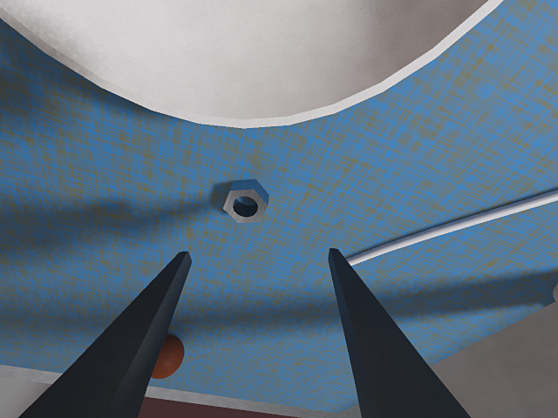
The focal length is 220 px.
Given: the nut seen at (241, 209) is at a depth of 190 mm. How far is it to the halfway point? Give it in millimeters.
95
